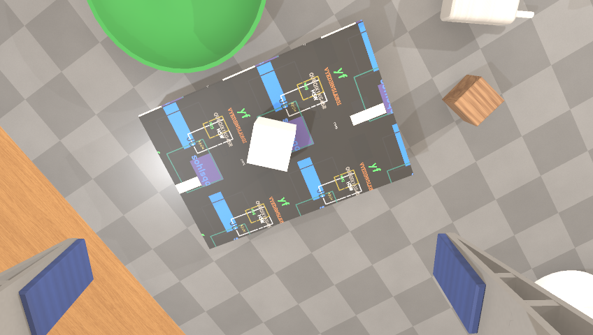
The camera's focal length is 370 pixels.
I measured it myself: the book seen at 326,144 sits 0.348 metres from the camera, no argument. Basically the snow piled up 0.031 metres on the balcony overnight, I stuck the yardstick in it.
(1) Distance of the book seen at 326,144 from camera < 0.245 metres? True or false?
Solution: false
